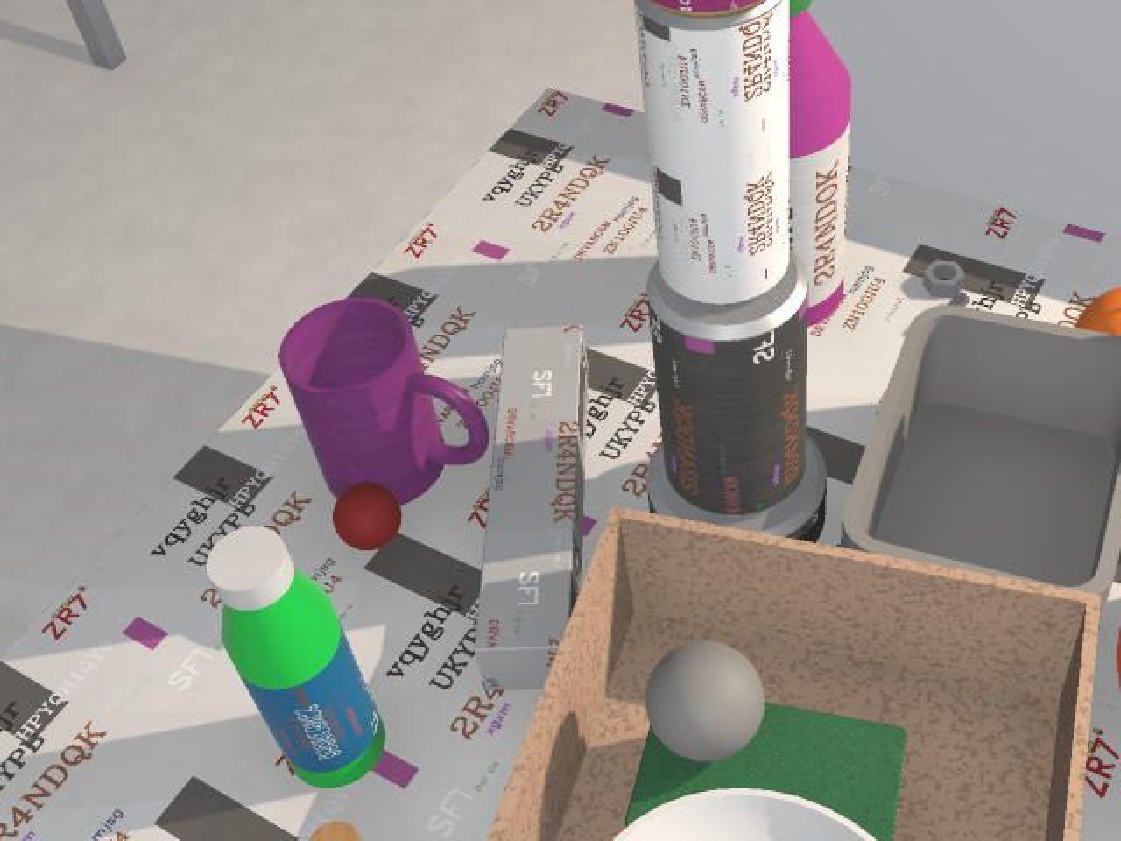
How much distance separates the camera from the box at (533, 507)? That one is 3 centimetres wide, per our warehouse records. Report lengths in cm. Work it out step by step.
Physical span ~ 3.0 cm (given)
Endpoints: (489, 503), (582, 512)
Span in the image = sqrt((582 - 489)**2 + (512 - 503)**2) = 93 px
Focal length ~ 1380 px
Distance from the camera = focal length * physical span / span in the image = 1380 * 3.0 / 93 = 44.5 cm
